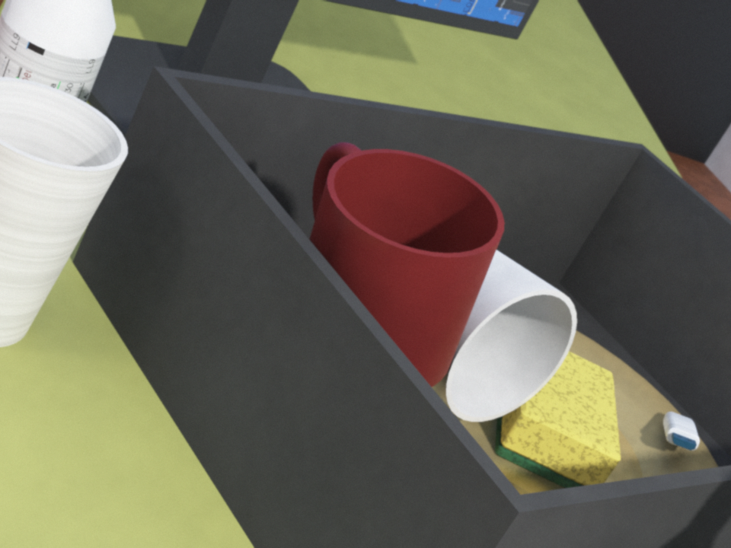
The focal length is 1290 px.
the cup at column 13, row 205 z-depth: 0.542 m
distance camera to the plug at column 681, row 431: 0.757 m
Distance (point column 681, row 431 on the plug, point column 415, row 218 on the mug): 0.246 m
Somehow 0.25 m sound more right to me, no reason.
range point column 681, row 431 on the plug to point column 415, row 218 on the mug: 0.246 m
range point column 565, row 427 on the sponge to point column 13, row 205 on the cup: 0.312 m
